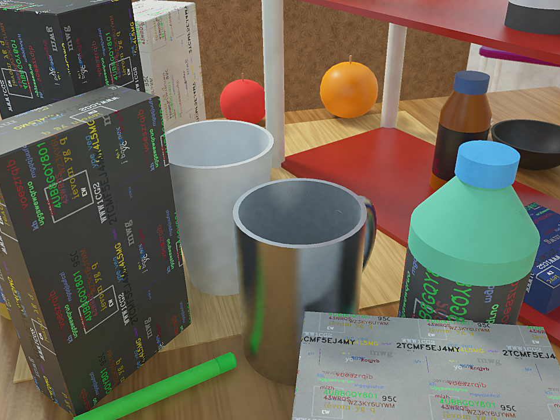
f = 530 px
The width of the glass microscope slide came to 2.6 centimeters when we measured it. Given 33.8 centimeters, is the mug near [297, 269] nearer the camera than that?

yep

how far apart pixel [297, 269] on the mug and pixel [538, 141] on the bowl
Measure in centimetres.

That's roughly 44.9 centimeters.

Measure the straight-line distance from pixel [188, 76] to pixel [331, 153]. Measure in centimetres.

17.9 centimeters or so.

